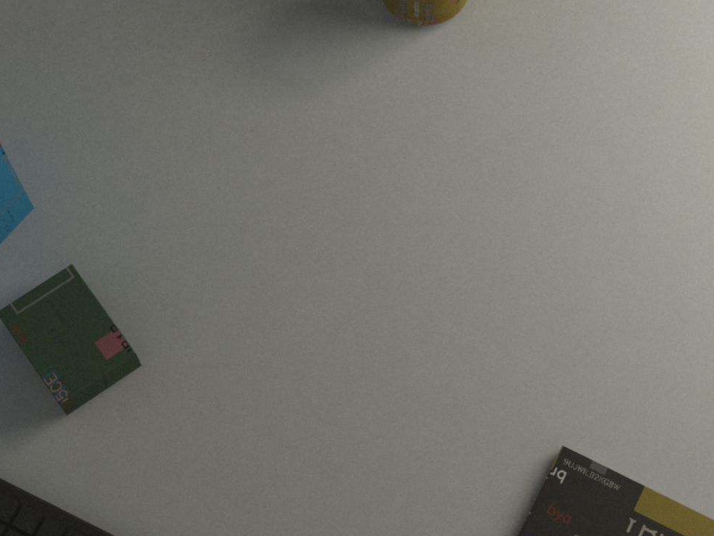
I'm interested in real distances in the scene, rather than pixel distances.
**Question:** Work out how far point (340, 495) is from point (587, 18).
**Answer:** 0.444 m or so.

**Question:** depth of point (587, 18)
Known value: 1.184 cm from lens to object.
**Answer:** Roughly 1.184 m. The 1.184 cm figure must have the wrong number or unit.

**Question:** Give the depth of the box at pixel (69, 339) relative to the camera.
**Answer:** Depth: 1.052 m.

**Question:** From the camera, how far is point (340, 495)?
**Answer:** 1.034 m or so.

